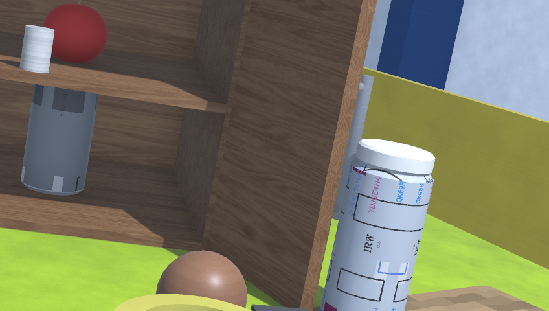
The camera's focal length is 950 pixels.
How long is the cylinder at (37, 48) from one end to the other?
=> ~40 mm
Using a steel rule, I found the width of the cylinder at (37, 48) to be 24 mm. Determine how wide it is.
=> 24 mm
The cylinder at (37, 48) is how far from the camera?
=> ~819 mm
